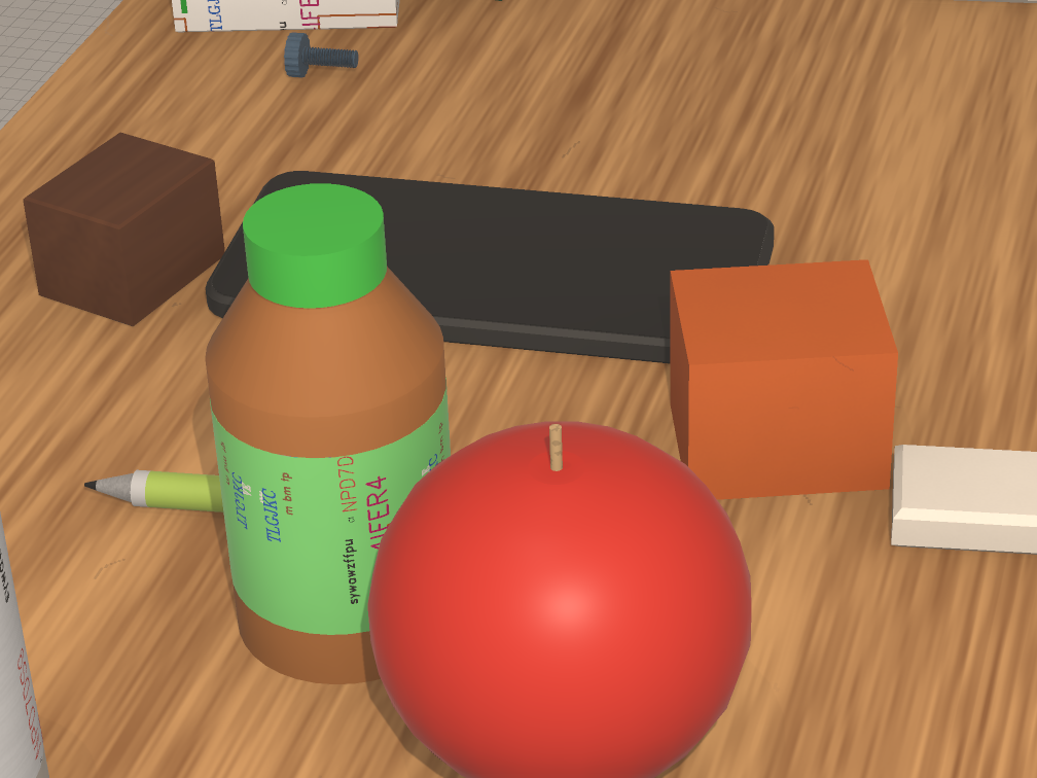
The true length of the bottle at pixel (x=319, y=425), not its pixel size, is 11.6 cm.
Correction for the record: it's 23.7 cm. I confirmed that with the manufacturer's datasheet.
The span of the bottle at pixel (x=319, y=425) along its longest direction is 23.7 cm.
